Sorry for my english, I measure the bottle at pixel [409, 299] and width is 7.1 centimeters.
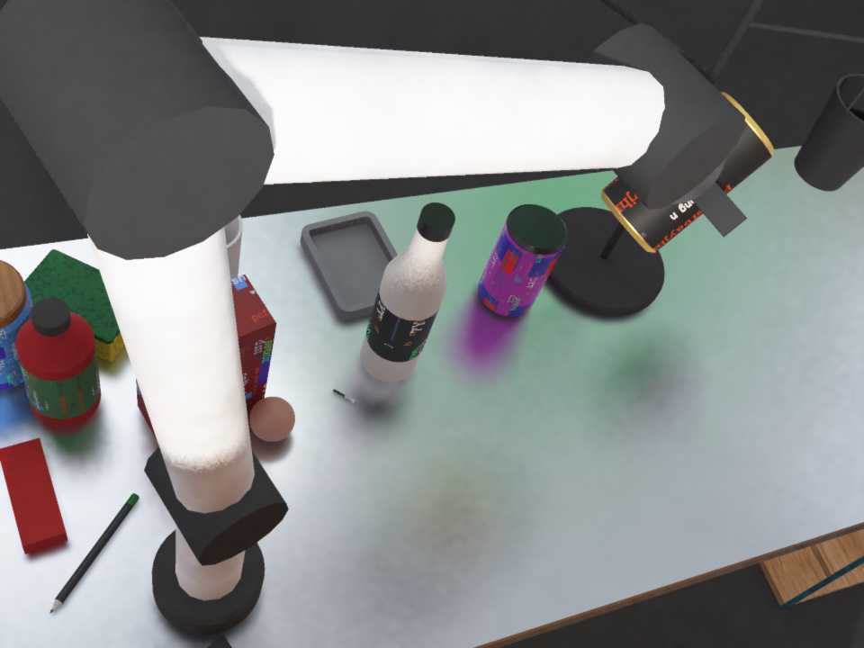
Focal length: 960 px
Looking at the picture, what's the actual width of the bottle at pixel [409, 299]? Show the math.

Actual span ≈ 7.1 cm (from the question)
So the width is 7.1 cm.
